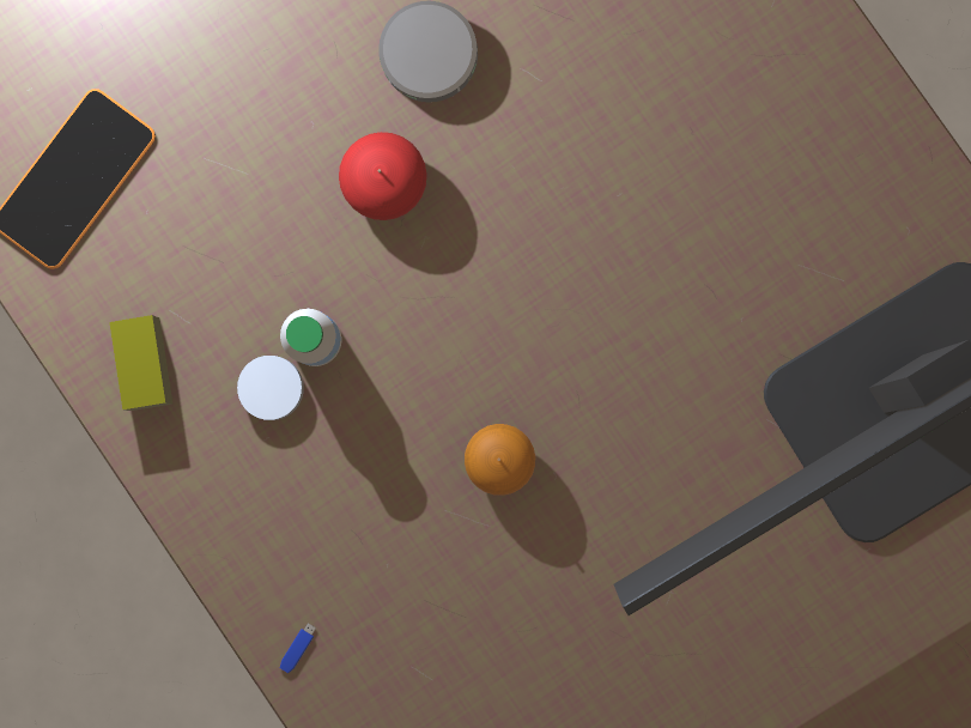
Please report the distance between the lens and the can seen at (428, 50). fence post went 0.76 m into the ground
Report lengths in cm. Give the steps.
Physical span ≈ 8.5 cm
Edges: (378, 51), (477, 51)
Apparent span = 477 − 378 = 99 px
Focal length ≈ 2750 px
Depth = focal length × physical span ÷ apparent span = 2750 × 8.5 ÷ 99 = 236.1 cm
